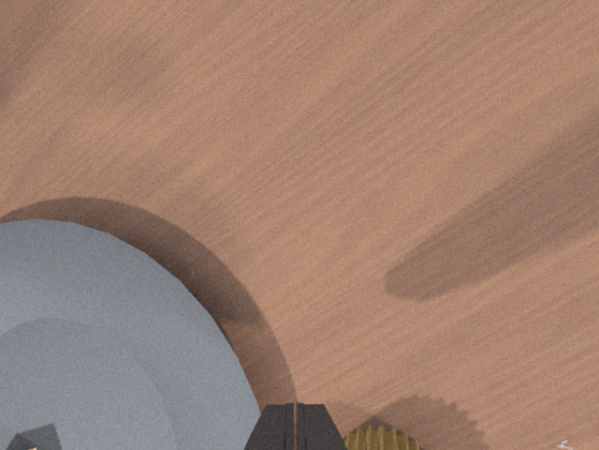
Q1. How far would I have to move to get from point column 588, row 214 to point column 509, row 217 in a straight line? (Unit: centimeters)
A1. Straight line: 2.5 centimeters.

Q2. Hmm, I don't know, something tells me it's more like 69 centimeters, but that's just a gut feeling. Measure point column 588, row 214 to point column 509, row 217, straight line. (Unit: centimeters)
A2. Roughly 2.5 centimeters in a straight line.

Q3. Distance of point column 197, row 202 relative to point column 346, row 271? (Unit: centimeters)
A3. roughly 7.3 centimeters

